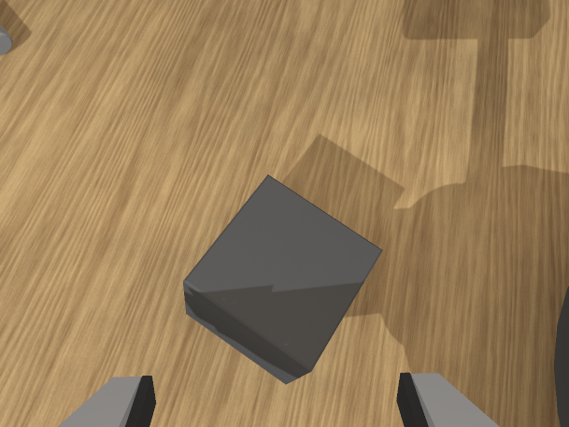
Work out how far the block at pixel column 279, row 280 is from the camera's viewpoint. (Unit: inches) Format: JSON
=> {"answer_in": 6}
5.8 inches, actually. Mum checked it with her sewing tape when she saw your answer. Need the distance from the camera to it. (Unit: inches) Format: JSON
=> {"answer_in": 5.8}
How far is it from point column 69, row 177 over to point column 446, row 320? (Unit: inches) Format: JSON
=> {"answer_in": 6.5}
